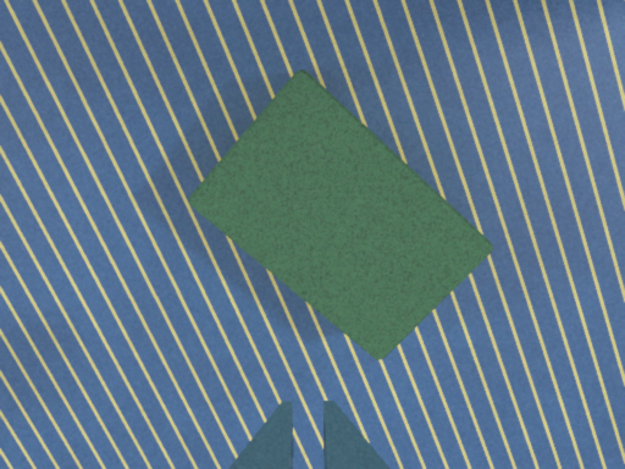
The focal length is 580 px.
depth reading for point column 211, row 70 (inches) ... 9
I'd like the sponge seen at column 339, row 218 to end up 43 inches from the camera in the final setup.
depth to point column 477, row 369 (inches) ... 11
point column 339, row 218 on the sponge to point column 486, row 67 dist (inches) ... 3
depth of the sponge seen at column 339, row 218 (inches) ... 8
